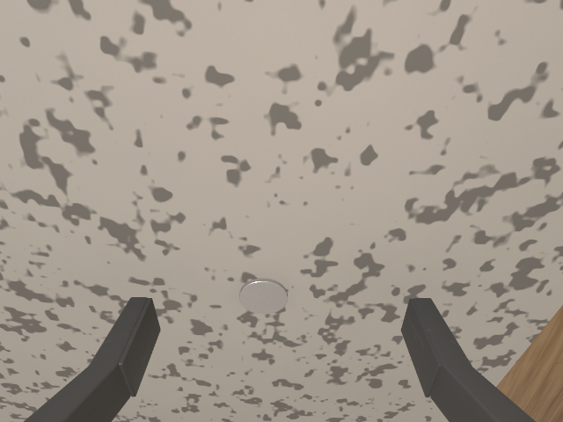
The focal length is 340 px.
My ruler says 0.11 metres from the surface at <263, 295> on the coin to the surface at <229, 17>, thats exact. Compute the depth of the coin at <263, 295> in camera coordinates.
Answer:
About 0.15 metres.
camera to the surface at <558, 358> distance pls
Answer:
About 0.18 metres.
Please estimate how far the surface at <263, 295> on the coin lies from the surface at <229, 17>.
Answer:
0.11 metres.
